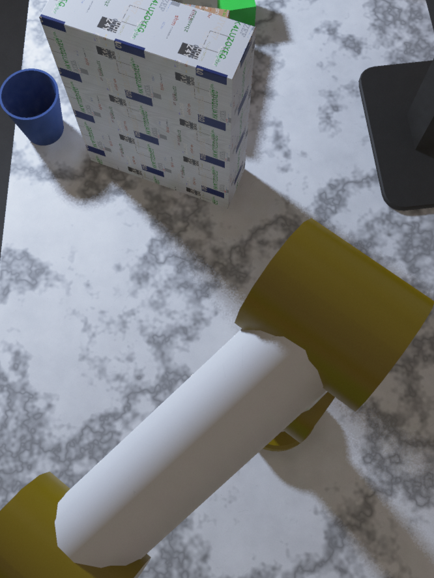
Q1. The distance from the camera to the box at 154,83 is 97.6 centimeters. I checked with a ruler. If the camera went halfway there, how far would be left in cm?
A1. 48.8

